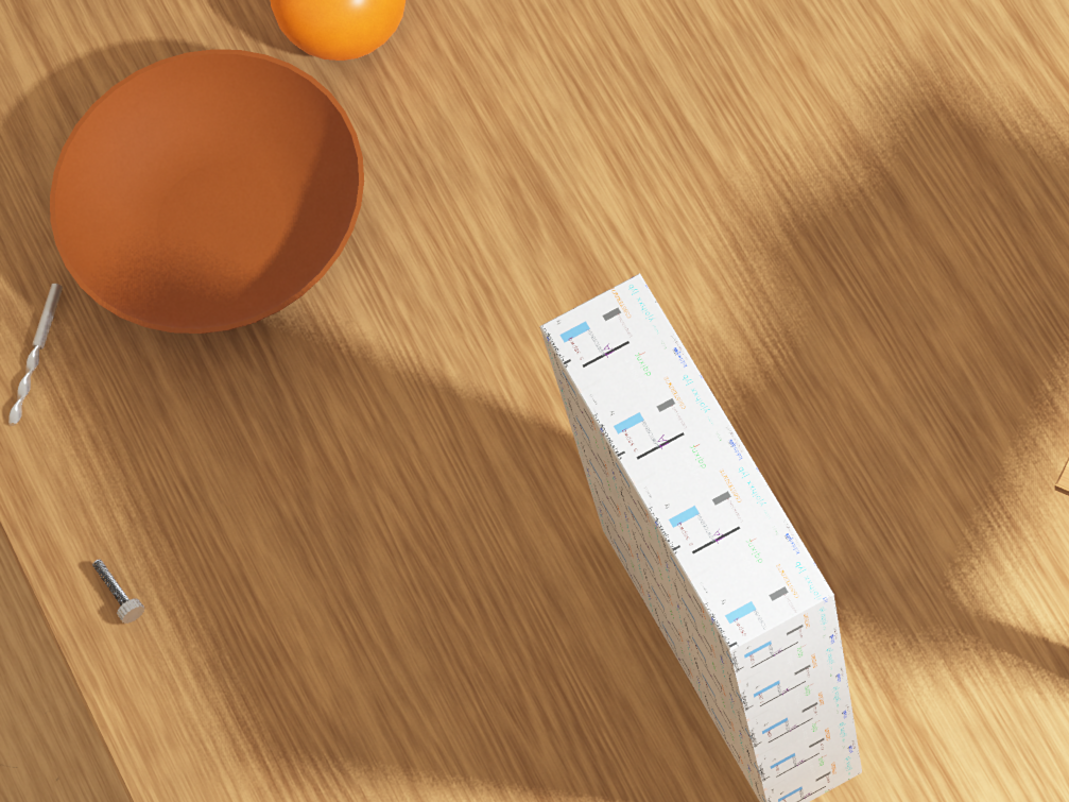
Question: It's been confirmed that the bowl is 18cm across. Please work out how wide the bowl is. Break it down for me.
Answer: True size ≈ 18.0 cm (given)
There's nothing to calculate: the width is 18.0 cm.
